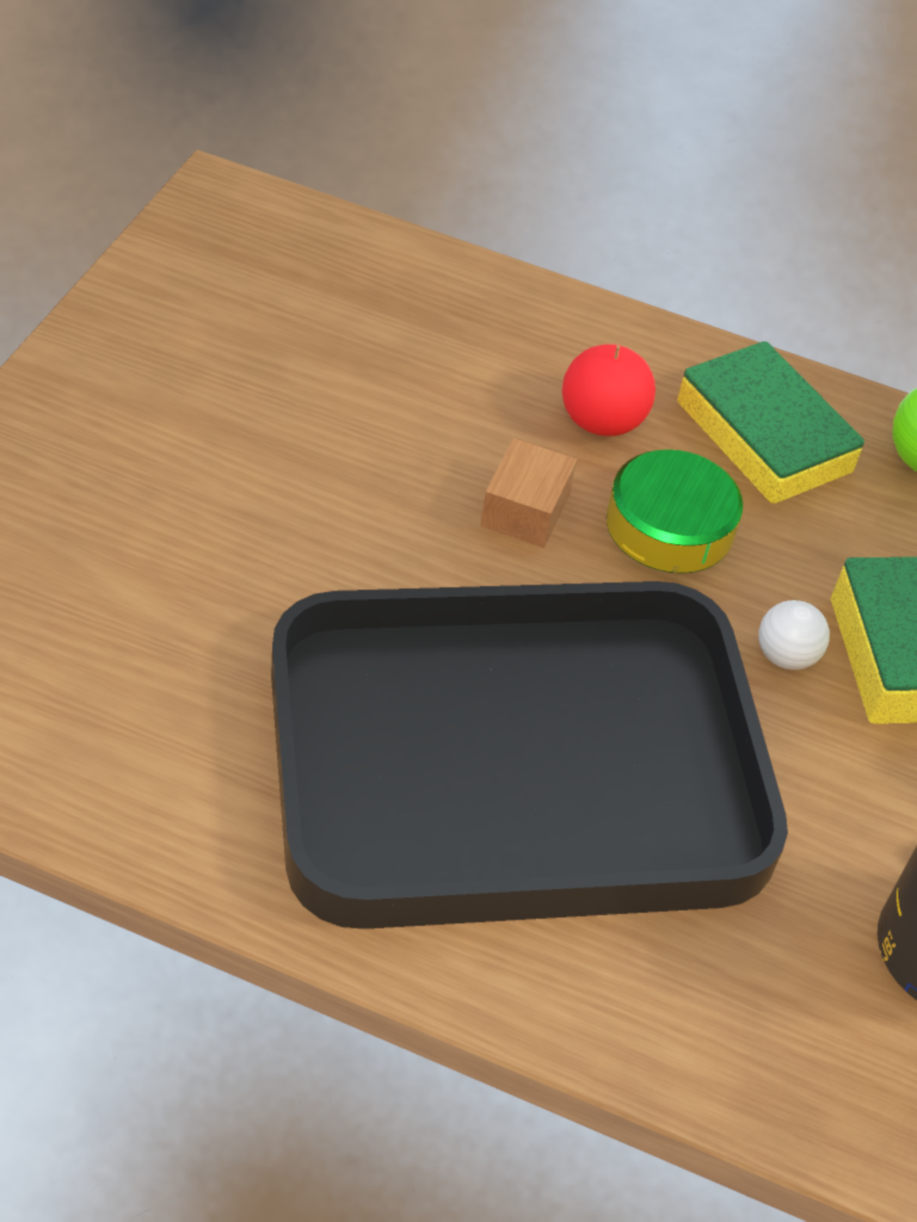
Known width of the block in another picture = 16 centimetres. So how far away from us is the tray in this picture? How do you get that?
Real size ≈ 28.0 cm
Edge pixels: (278, 764), (763, 735)
Apparent size = √((763 - 278)² + (764 - 735)²) = 486 px
Focal length ≈ 1810 px
Depth = focal length × real size / apparent size = 1810 × 28.0 / 486 = 104.3 cm
